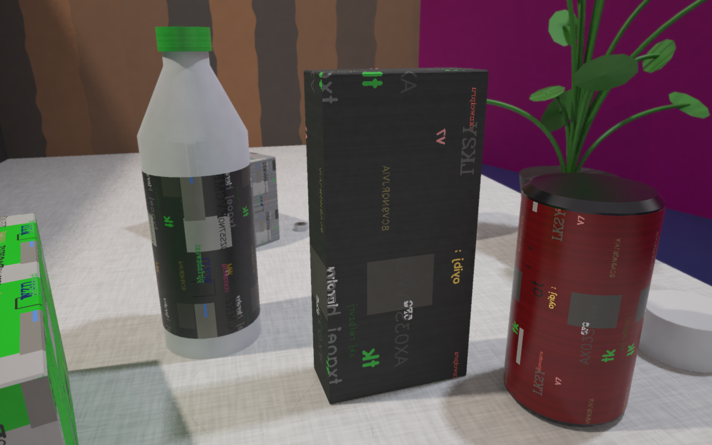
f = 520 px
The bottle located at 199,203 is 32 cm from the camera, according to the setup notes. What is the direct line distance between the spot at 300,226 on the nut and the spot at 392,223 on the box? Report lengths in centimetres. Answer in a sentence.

I get 32.3 cm.

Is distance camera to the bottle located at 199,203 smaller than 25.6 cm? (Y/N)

N

